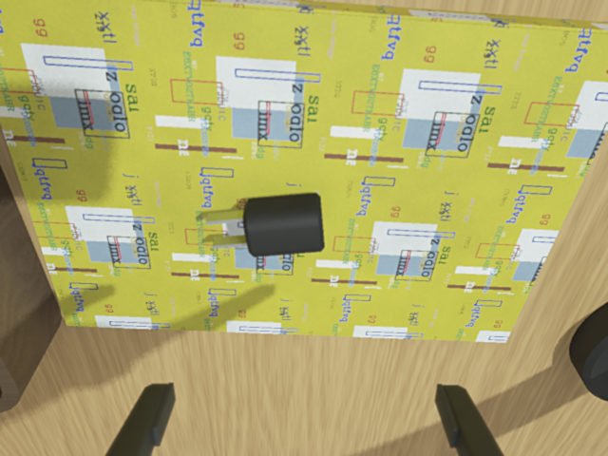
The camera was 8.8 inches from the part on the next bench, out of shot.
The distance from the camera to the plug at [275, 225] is 7.4 inches.
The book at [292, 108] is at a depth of 7.1 inches.
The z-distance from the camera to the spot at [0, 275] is 8.3 inches.
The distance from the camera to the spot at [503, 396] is 12.5 inches.
